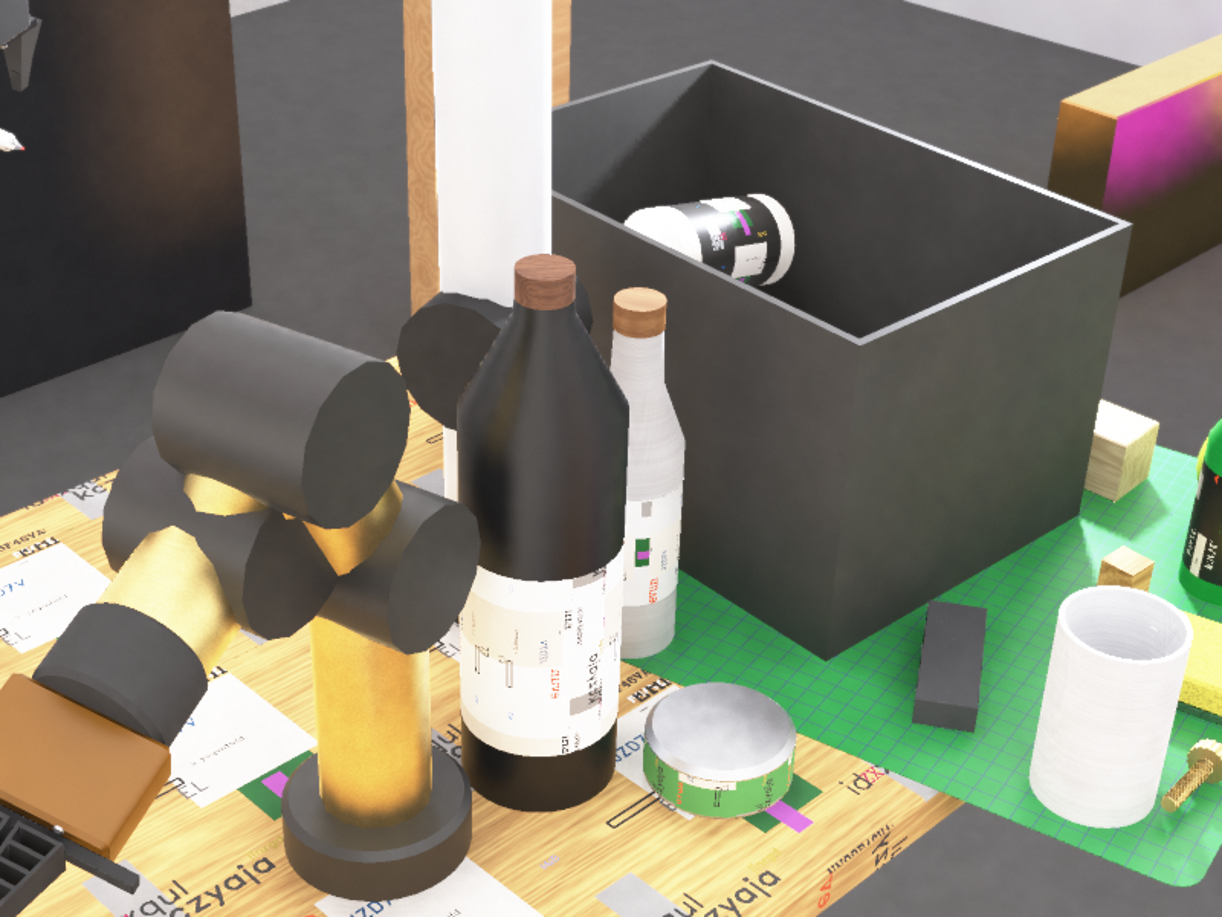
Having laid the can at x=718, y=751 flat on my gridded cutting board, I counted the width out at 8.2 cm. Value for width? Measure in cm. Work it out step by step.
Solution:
Real span ≈ 8.2 cm (your figure)
Answer: 8.2 cm
